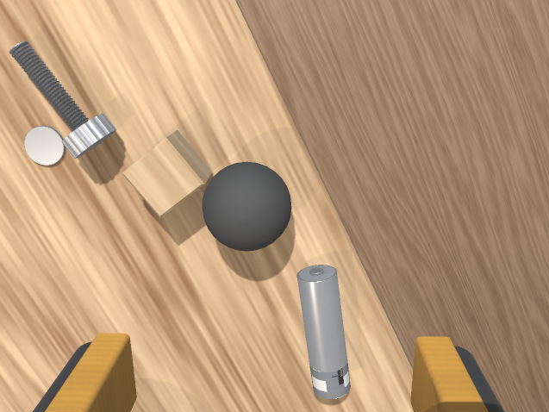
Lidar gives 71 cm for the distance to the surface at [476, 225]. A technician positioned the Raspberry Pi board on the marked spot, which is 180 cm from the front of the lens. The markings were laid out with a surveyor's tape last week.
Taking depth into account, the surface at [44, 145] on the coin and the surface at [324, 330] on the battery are 12.9 cm apart.
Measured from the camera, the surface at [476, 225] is 71 cm away.
